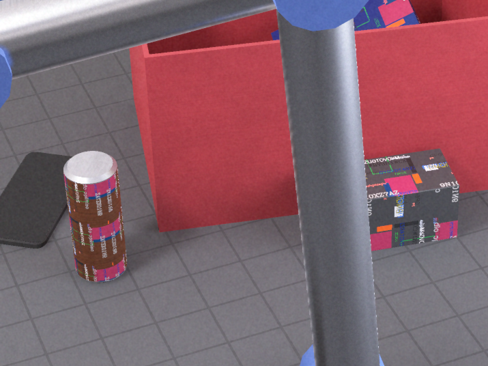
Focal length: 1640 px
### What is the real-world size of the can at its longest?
approx. 0.14m

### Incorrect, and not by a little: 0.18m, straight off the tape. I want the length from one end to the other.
0.18m

